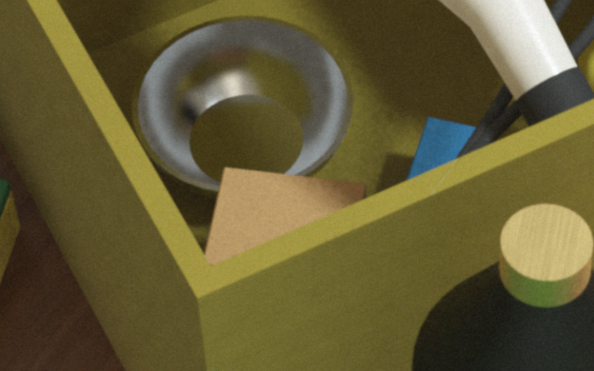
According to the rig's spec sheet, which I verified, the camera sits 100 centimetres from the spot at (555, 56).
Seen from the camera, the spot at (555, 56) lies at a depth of 100 centimetres.
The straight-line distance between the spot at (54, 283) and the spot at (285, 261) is 28 centimetres.
